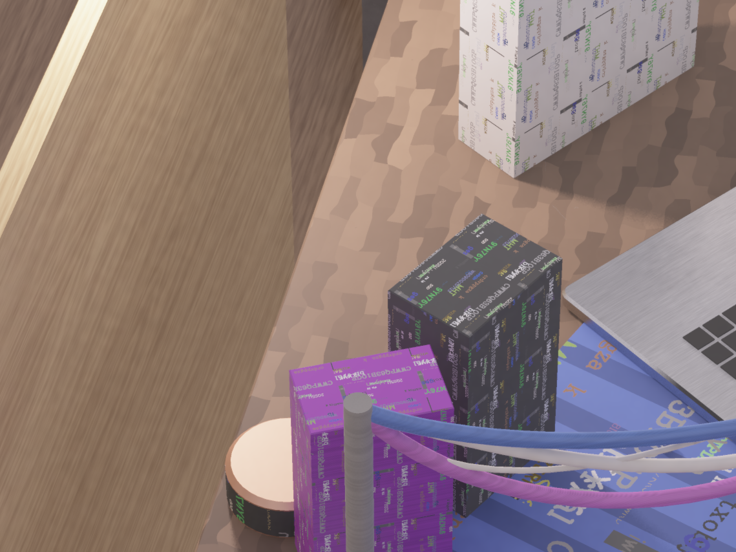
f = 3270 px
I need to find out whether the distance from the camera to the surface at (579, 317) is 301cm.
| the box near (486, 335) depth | 209cm |
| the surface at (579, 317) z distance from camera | 232cm |
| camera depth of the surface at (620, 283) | 233cm |
